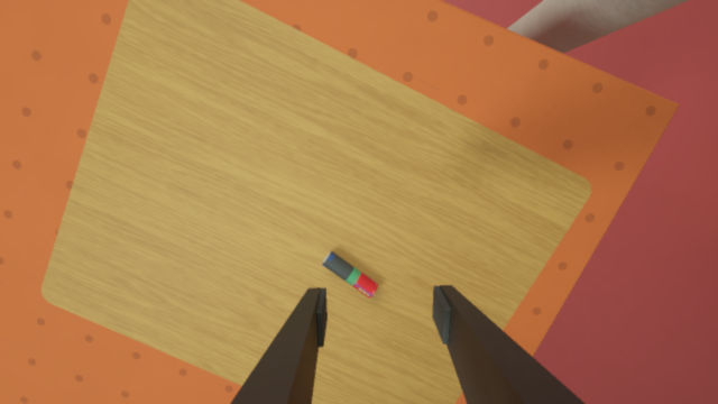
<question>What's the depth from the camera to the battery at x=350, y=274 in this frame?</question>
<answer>Looks like 10.5 inches.</answer>
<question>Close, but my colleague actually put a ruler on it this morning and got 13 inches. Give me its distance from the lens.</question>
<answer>I'll go with the given 13 inches.</answer>
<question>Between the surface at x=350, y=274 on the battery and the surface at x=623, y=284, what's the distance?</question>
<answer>It comes to 52.3 inches.</answer>
